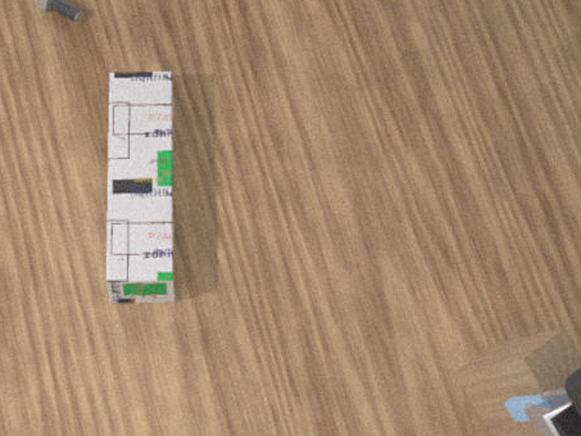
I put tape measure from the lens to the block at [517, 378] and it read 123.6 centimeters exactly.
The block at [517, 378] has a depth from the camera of 123.6 centimeters.
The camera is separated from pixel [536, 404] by 118.5 centimeters.
